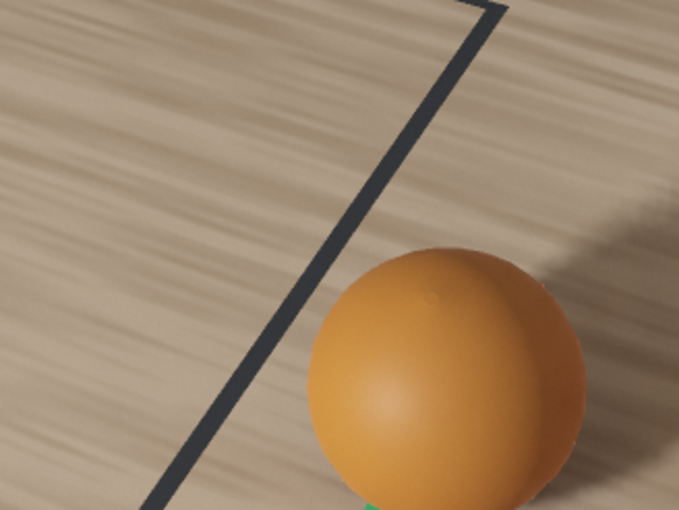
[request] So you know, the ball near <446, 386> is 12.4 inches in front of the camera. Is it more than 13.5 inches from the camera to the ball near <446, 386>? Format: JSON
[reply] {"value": false}
